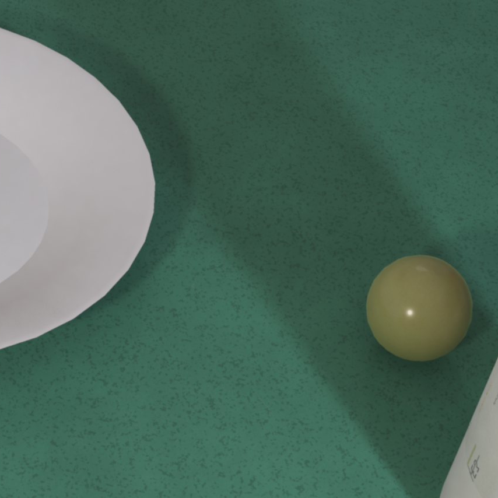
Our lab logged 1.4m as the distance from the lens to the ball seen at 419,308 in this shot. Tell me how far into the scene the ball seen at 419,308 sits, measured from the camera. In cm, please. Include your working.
Depth = 140.0 cm, as given
So the depth is 140.0 cm.
